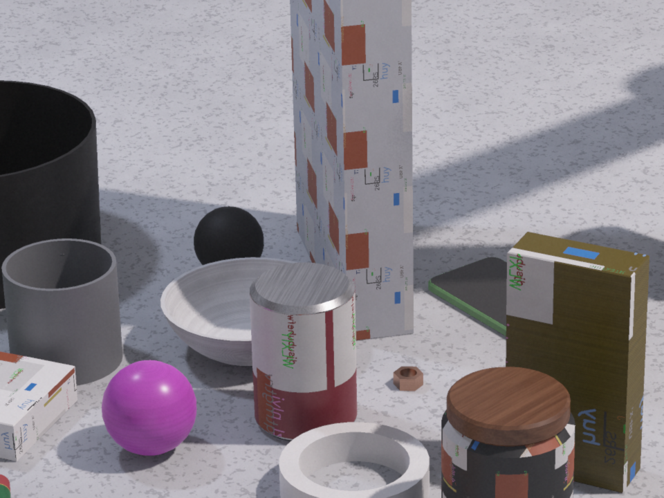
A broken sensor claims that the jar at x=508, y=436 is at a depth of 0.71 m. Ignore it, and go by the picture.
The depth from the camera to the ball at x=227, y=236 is 1.89 m.
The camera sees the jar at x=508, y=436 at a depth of 1.5 m.
